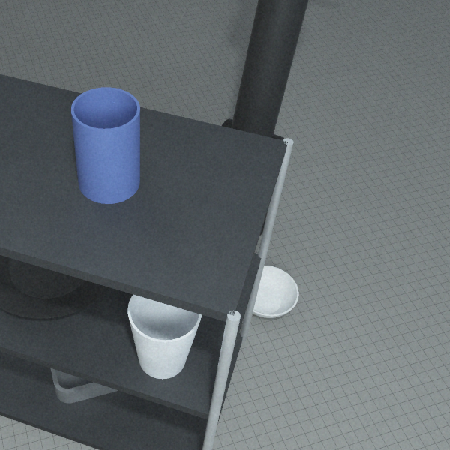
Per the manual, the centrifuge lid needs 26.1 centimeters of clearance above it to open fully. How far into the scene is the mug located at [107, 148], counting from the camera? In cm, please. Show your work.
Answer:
Real size: about 12.7 cm
Opposite edges: (105, 87), (105, 203)
Size in the image = 203 - 87 = 116 px
Focal length: about 640 px
Distance from the camera = focal length * real size / size in the image = 640 * 12.7 / 116 = 70.1 cm
